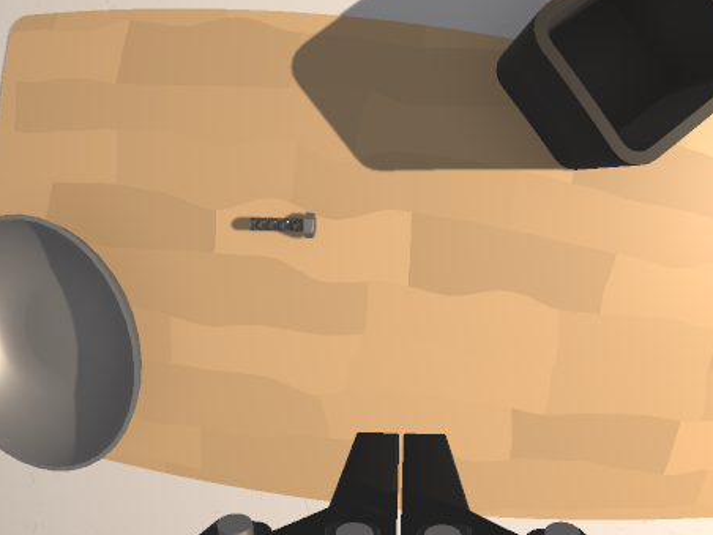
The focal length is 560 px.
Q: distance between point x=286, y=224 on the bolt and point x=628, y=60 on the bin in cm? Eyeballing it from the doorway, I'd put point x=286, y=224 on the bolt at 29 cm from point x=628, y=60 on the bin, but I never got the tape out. 22.6 cm.
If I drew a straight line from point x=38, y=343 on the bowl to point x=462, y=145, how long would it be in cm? 30.4 cm.
